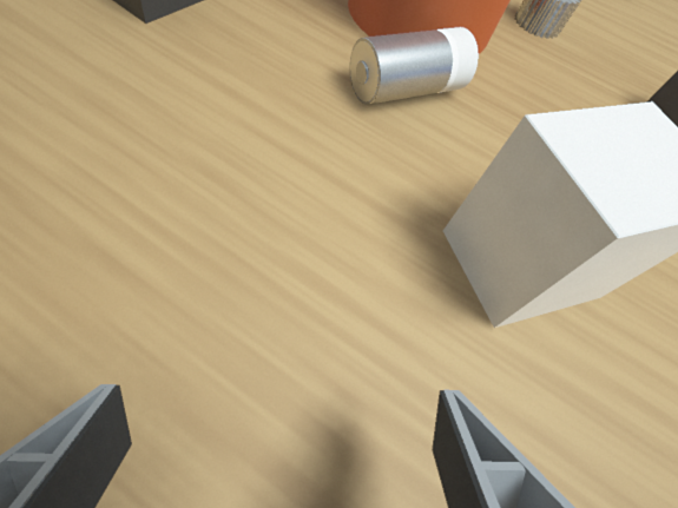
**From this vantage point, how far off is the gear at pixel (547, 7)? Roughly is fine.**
23 cm.

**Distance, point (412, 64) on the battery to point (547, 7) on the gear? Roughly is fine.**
12 cm.

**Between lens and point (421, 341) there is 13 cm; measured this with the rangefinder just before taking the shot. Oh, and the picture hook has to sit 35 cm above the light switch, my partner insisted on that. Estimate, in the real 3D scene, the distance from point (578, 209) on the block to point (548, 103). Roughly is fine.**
14 cm.

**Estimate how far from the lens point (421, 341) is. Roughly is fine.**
13 cm.

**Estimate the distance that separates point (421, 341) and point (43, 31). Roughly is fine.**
20 cm.

